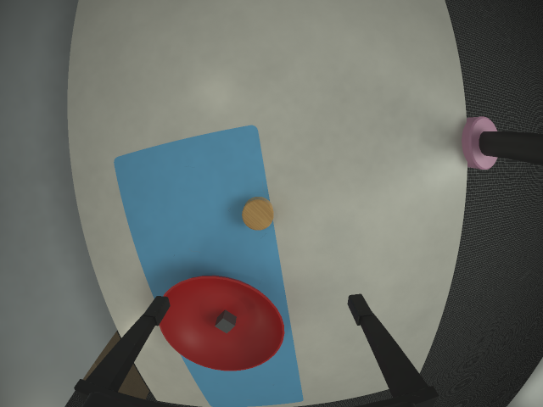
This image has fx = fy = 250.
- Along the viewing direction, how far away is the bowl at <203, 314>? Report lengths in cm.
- 36.5 cm
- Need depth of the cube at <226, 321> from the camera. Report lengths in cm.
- 34.2 cm
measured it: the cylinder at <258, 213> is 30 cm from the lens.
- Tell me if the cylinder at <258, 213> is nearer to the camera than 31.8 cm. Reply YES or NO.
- YES
